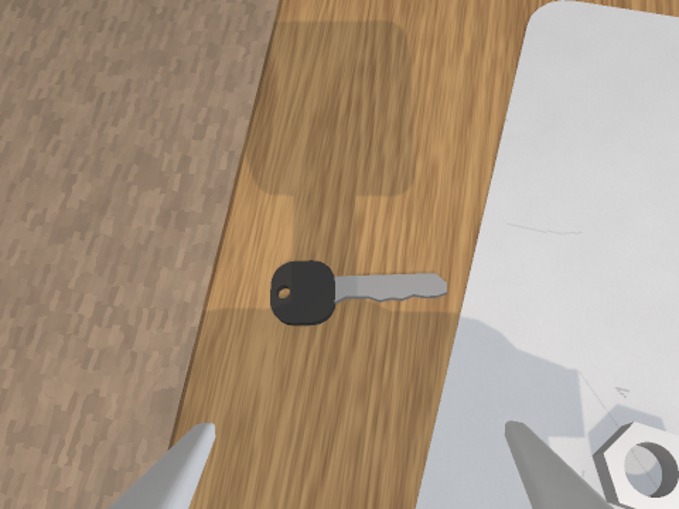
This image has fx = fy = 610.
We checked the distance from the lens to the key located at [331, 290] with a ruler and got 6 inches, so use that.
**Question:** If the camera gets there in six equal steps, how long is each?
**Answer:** 1 inch

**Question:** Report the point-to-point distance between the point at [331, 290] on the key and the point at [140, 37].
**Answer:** 43.6 inches

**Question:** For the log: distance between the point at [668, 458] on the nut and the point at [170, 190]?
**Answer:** 37.3 inches

